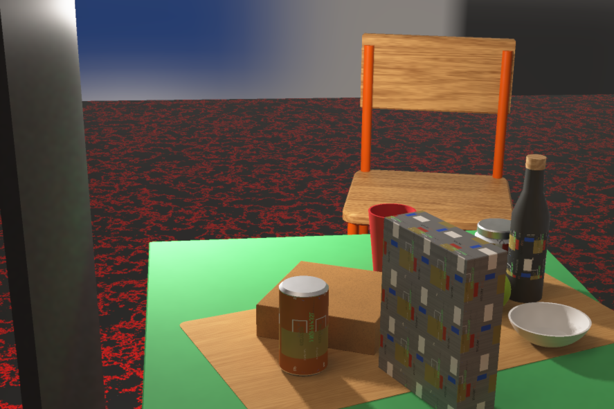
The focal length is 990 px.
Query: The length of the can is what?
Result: 0.13 m
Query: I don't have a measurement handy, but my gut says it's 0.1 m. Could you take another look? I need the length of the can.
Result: 0.13 m
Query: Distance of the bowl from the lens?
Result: 1.48 m
